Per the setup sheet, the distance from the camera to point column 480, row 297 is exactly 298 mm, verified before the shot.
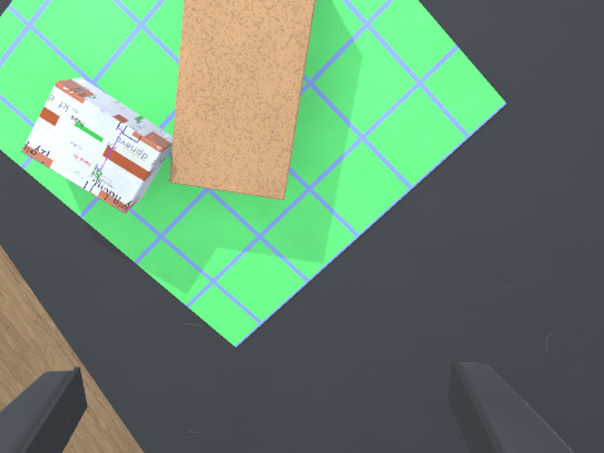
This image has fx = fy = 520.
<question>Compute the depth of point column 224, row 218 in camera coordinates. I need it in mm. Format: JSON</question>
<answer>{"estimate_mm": 282}</answer>
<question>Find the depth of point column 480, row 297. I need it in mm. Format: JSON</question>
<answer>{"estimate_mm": 298}</answer>
